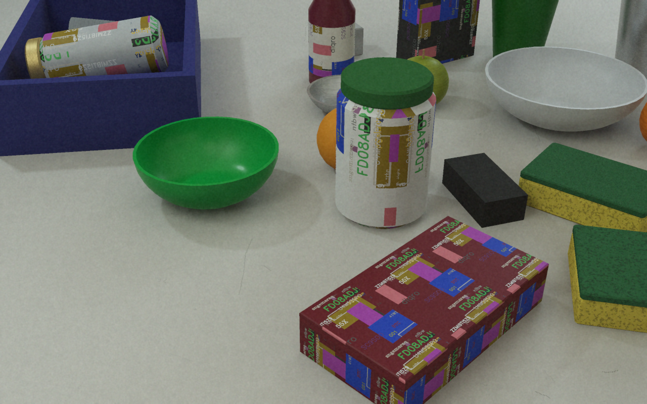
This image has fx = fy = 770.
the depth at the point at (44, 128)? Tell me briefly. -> About 75.5 cm.
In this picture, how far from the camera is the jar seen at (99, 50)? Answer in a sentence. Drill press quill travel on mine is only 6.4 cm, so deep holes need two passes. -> The depth is 78.5 cm.
